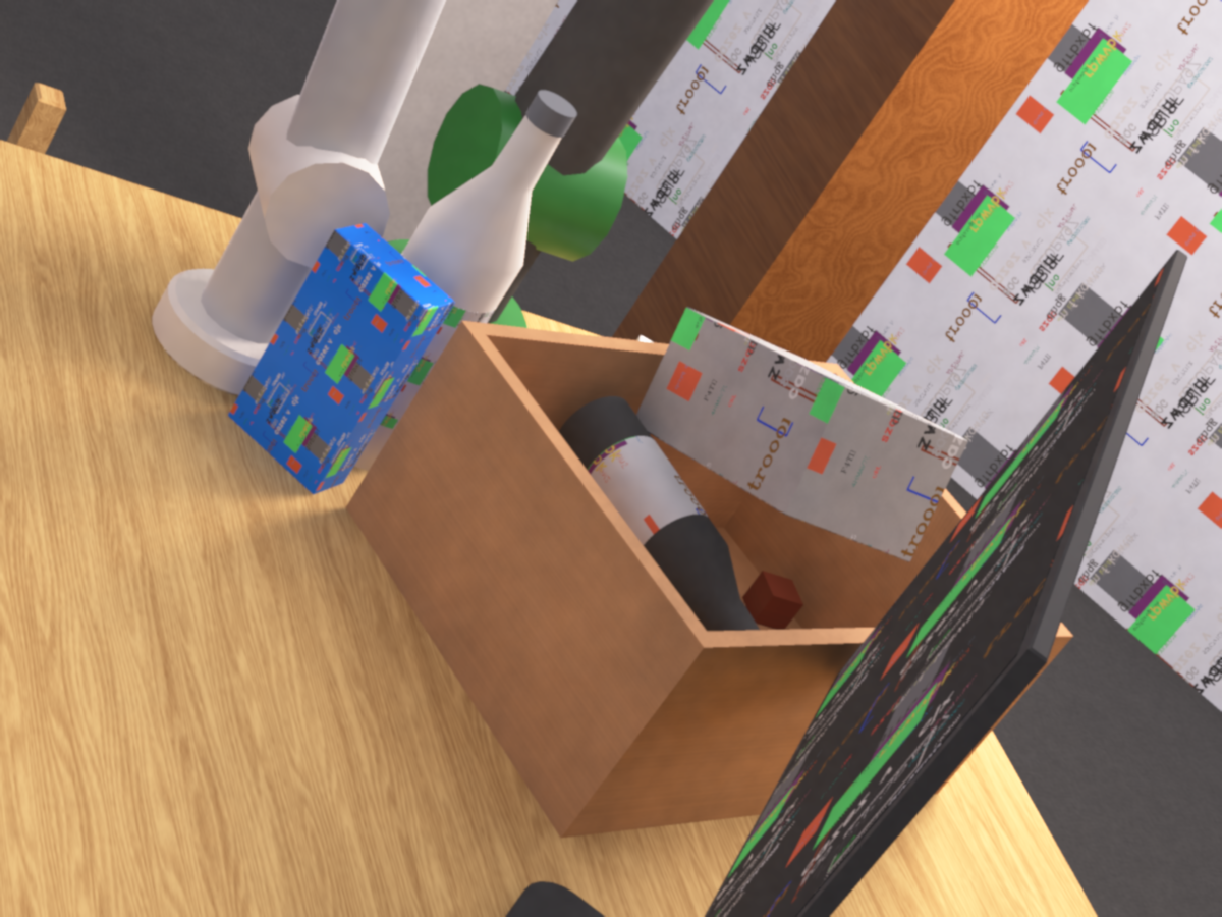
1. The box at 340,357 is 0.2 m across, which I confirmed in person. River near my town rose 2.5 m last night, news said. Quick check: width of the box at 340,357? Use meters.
0.2 m
